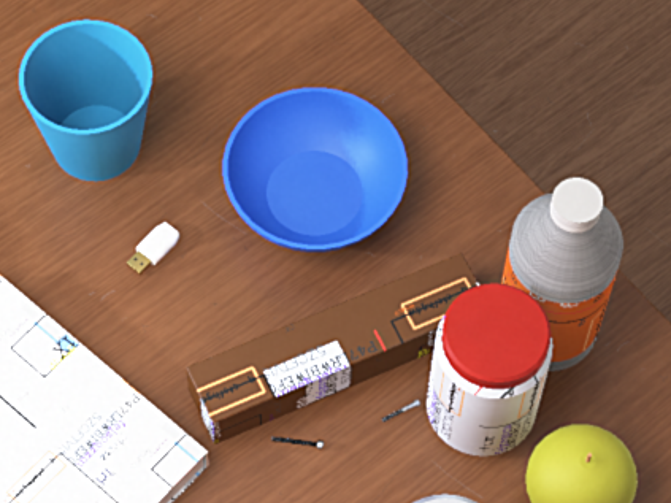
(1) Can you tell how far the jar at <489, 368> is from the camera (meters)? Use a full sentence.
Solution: Measured from the camera, the jar at <489, 368> is 1.28 meters away.
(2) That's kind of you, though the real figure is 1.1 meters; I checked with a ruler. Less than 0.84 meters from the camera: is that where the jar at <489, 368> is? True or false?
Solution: false
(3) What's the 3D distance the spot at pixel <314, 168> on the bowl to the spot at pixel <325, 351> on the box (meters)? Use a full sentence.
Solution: Going straight from the spot at pixel <314, 168> on the bowl to the spot at pixel <325, 351> on the box covers 0.13 meters.
